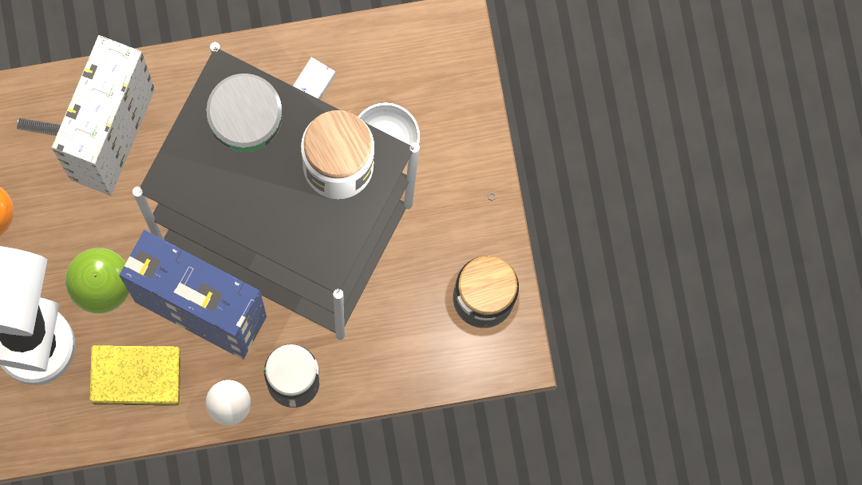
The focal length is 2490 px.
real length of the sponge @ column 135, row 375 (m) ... 0.11
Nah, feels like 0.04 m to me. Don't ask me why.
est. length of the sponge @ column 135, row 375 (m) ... 0.11
